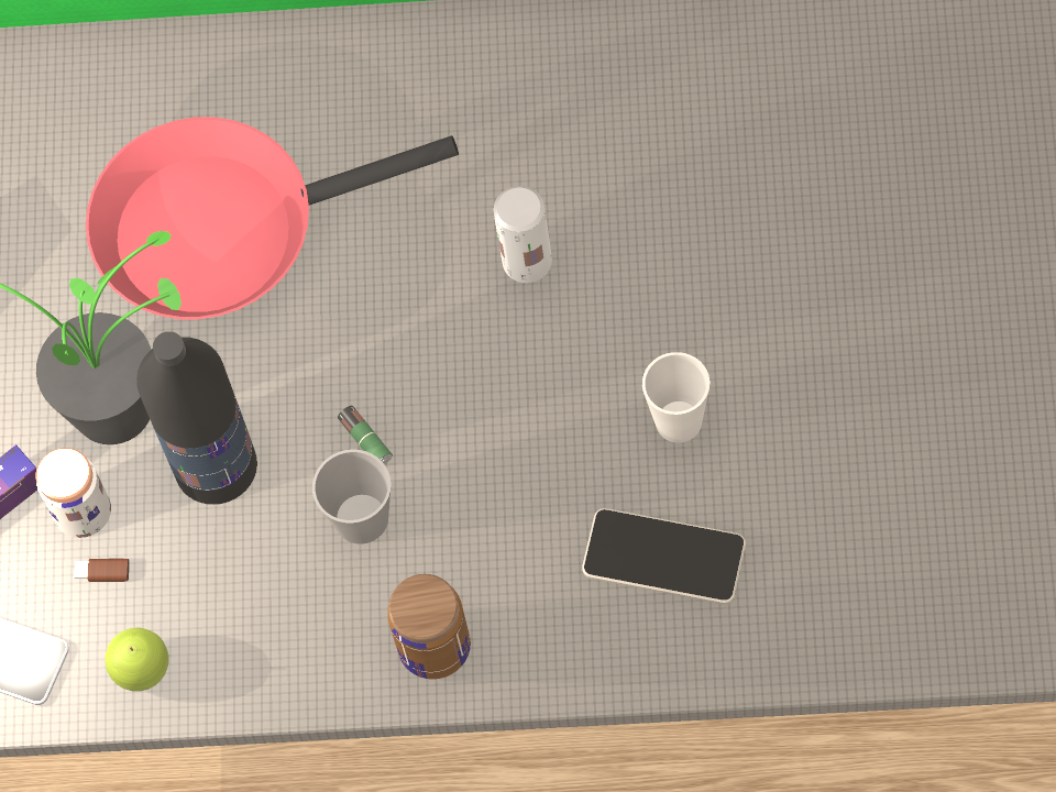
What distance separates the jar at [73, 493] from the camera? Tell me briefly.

360 cm from the camera.

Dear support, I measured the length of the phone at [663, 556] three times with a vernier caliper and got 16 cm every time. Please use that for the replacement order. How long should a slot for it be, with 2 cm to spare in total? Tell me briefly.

That comes to 18 cm.

